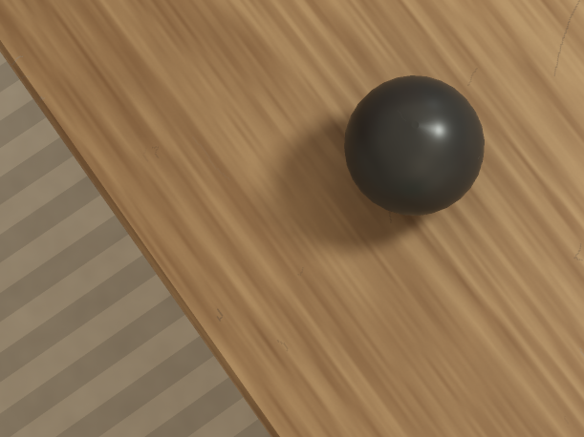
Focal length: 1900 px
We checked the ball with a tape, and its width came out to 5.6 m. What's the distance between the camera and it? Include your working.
5.6 m can't be right, so I'll go by the picture.
Physical size: about 5.6 cm
Edges: (344, 145), (484, 145)
Size in pixels = 484 - 344 = 140 px
Distance = focal length * physical size / size in pixels = 1900 * 5.6 / 140 = 76.0 cm
